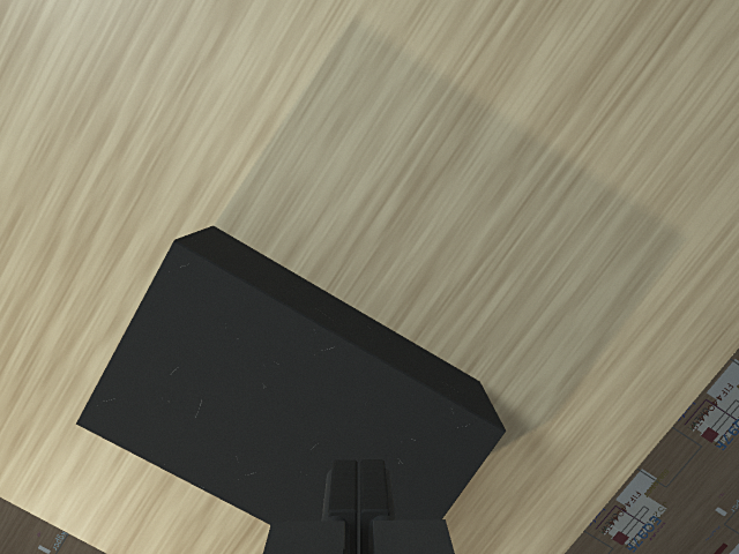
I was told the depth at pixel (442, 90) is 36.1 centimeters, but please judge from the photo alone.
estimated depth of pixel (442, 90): 28.9 centimeters
